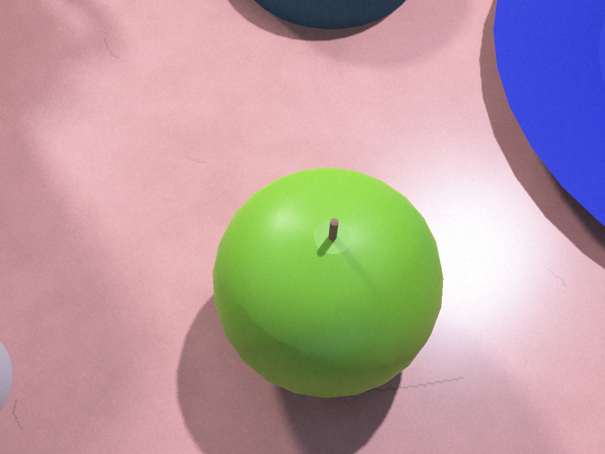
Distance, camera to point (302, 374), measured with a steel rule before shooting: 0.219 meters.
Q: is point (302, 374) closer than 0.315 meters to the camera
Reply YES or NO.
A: YES
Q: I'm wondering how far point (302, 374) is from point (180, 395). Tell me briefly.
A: The direct distance between point (180, 395) and point (302, 374) works out to 0.065 meters.
